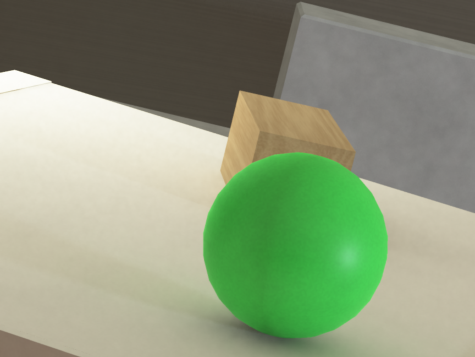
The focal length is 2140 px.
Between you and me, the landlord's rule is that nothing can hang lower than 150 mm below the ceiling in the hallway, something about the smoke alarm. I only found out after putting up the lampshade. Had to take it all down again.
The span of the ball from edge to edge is 47 mm.
